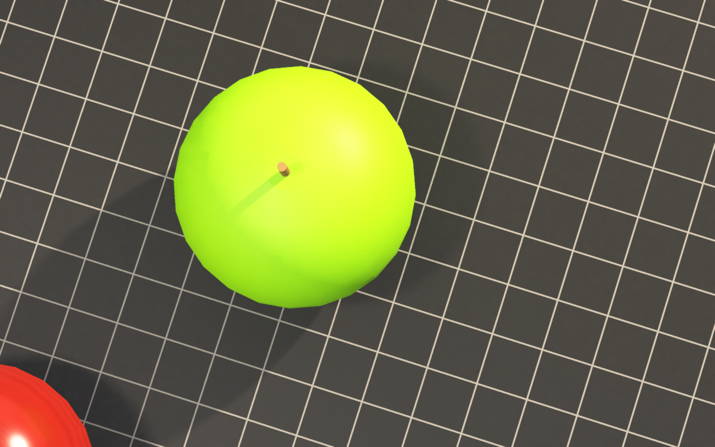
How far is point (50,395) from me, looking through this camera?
The camera is separated from point (50,395) by 21 in.

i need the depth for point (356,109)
The distance between the lens and point (356,109) is 20 in.

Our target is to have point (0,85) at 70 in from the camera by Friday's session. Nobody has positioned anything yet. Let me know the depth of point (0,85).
The camera sees point (0,85) at a depth of 23 in.

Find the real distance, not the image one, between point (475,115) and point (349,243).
The direct distance between point (475,115) and point (349,243) works out to 3 in.

